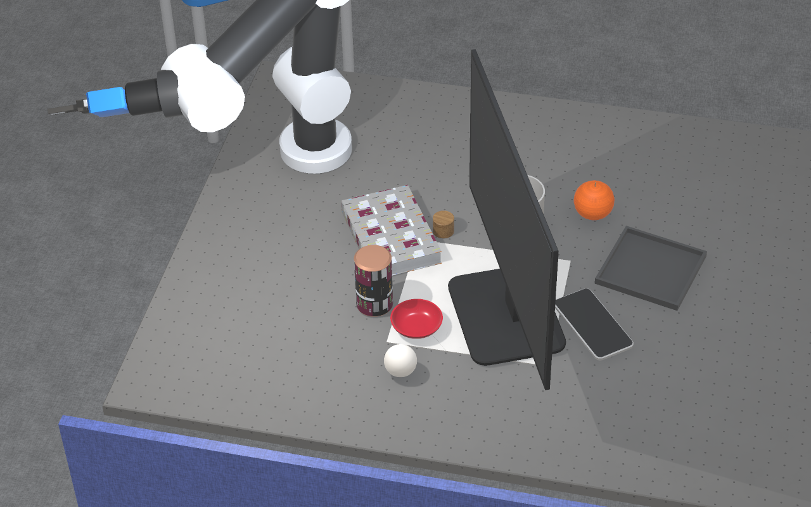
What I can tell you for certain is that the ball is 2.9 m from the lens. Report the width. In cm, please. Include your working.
Distance = 290.0 cm (given)
Edge pixels: (384, 360), (416, 360)
Size in the image = 416 − 384 = 32 px
Focal length ≈ 1710 px
Actual size = distance × size in the image ÷ focal length = 290.0 × 32 ÷ 1710 = 5.4 cm
